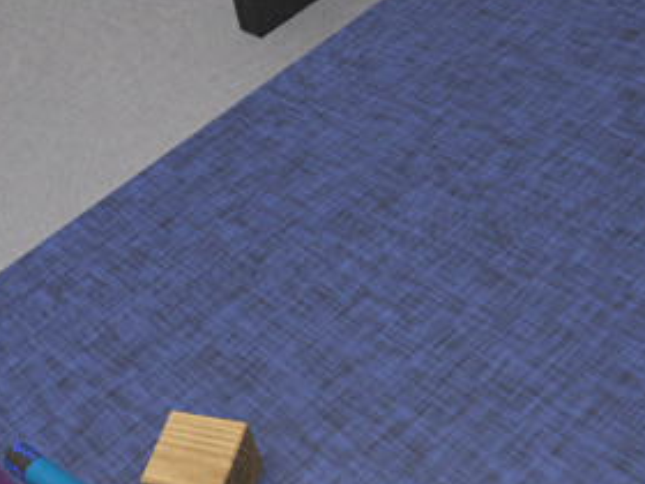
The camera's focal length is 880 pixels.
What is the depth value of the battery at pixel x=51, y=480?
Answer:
15 inches.
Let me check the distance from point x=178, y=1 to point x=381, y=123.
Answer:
82 inches.
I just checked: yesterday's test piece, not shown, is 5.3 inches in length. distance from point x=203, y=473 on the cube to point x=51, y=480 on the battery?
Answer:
3 inches.
